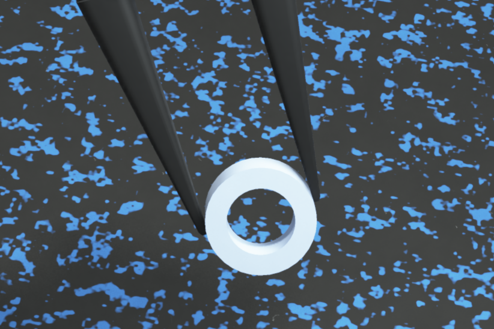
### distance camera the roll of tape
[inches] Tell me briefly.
The depth is 40.5 inches.

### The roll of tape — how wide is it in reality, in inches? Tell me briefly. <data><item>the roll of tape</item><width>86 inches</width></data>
It looks closer to 2 inches, so I'd double-check that 86 inches.

